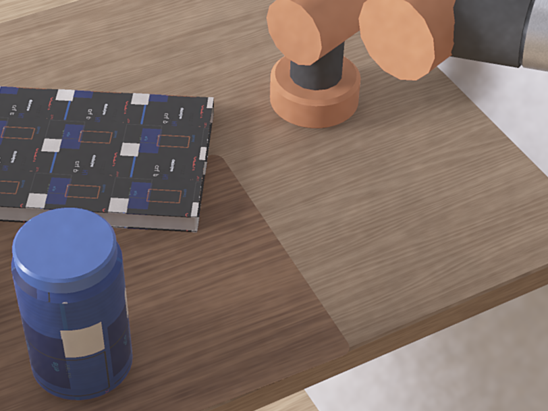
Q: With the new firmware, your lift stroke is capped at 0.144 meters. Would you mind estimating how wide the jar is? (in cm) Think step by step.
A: Distance ≈ 87.9 cm
Edge pixels: (19, 309), (126, 298)
Size in pixels = √((126 - 19)² + (309 - 298)²) = 108 px
Focal length ≈ 1210 px
Physical size = distance × size in pixels / focal length = 87.9 × 108 / 1210 = 7.8 cm
